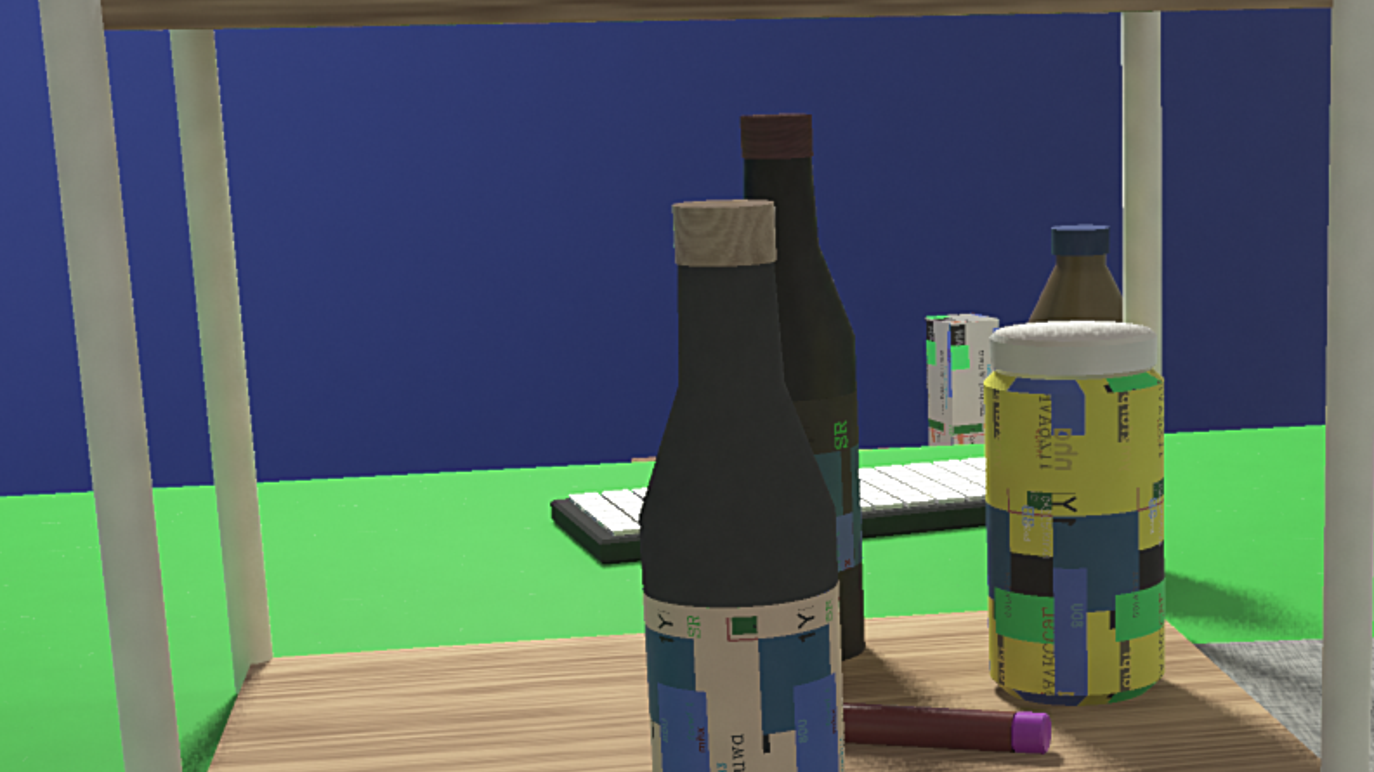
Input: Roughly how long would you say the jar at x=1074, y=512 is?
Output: roughly 15.2 cm
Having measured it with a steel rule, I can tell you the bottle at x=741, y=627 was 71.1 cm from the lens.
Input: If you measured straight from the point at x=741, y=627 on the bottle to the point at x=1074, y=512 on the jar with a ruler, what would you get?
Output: roughly 25.4 cm
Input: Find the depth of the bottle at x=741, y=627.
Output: 71.1 cm
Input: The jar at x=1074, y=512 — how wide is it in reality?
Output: roughly 7 cm
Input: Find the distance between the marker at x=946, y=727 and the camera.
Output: roughly 90.1 cm
